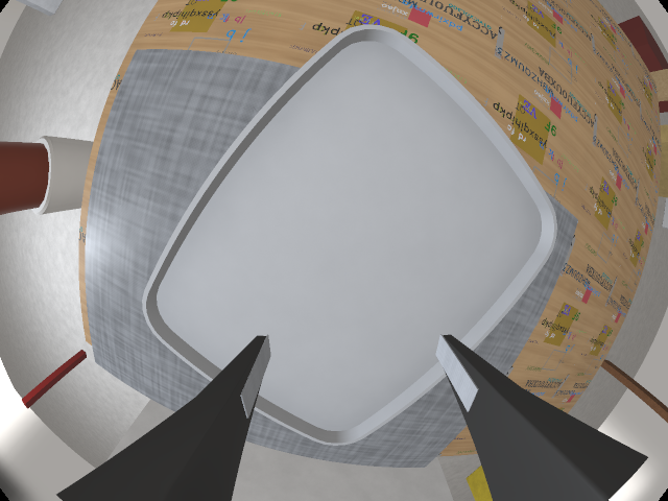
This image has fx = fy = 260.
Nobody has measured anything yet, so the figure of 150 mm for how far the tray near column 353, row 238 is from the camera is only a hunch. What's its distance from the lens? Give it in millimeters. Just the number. 172
